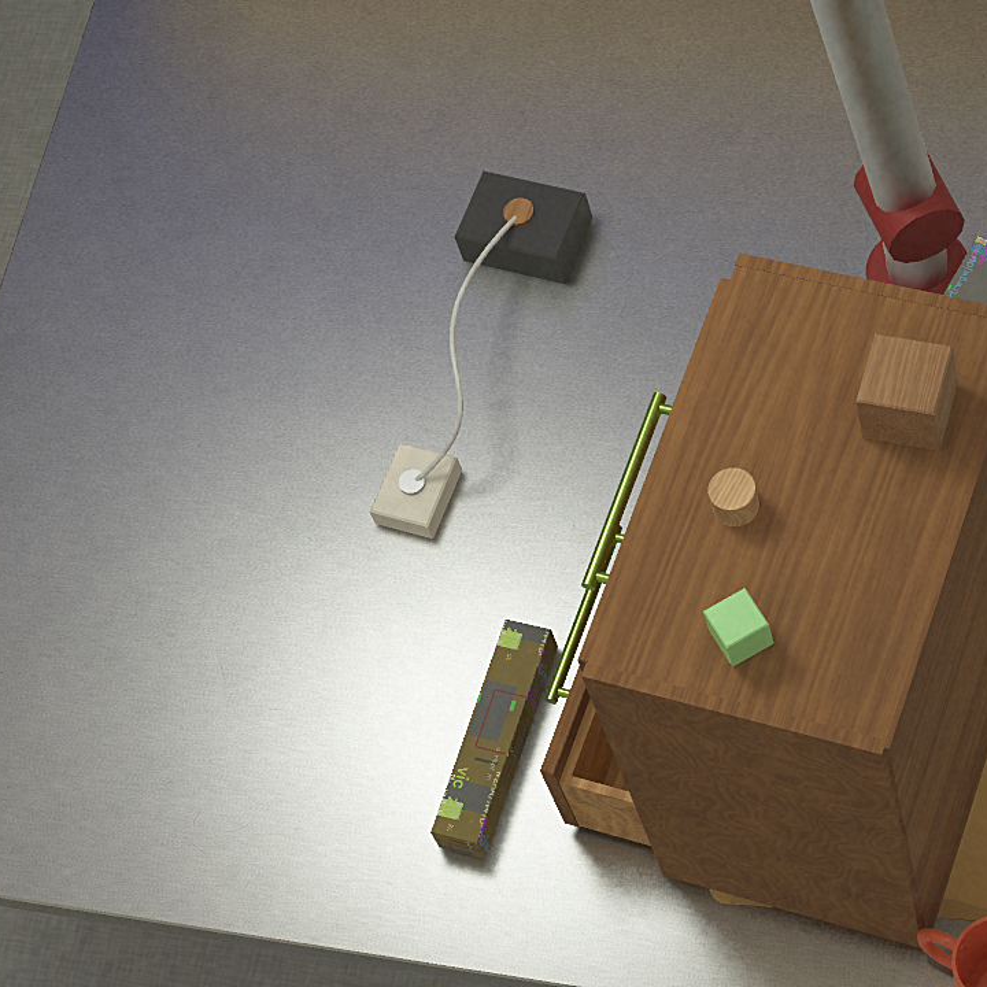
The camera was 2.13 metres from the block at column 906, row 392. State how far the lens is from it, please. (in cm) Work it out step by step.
Depth ≈ 213.0 cm (from the question)
No estimate is needed, so the answer is 213.0 cm.
